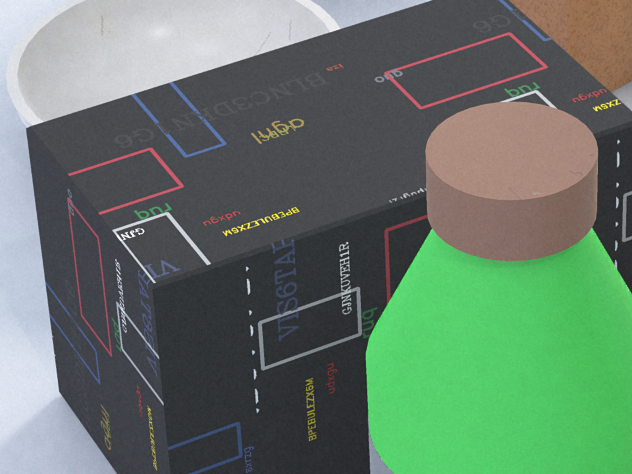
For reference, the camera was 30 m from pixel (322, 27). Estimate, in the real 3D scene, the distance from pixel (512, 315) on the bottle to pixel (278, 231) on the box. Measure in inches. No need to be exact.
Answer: 5 inches
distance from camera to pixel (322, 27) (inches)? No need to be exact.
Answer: It looks closer to 30 inches, so I'd double-check that 30 m.
